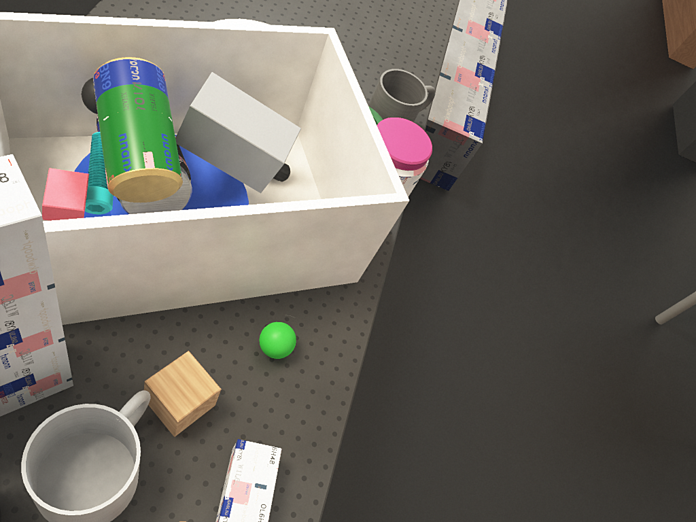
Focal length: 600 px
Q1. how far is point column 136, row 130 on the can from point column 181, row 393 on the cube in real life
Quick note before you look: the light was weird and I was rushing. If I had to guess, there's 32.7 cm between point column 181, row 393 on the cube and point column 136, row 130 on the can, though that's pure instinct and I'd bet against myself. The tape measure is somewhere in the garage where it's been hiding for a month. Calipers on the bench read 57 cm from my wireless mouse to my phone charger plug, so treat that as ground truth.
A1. 24.3 cm

